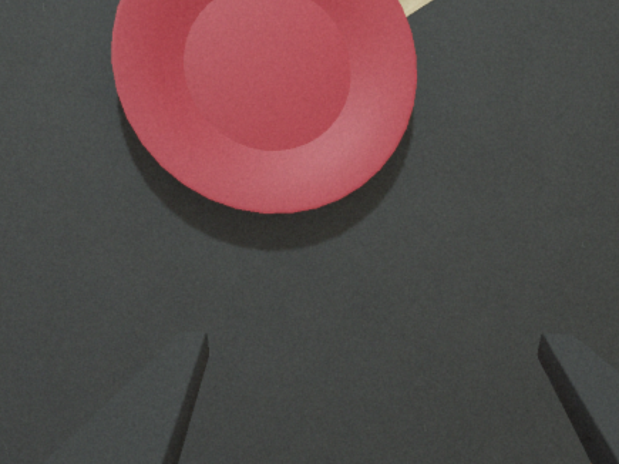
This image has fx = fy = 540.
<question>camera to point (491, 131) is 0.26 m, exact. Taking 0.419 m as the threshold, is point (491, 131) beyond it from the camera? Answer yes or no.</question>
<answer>No</answer>
